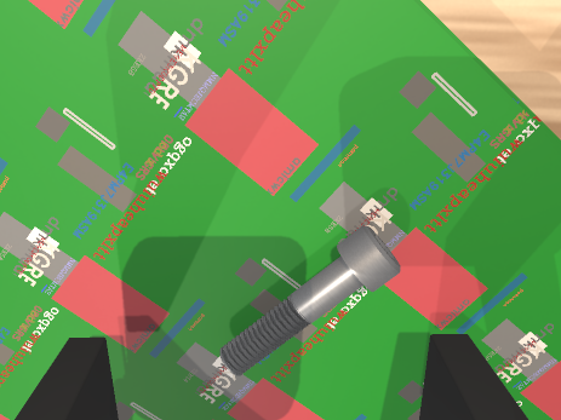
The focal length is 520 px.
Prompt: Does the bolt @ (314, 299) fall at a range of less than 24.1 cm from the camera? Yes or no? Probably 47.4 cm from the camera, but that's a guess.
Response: Yes.

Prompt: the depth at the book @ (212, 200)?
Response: ~11.1 cm.

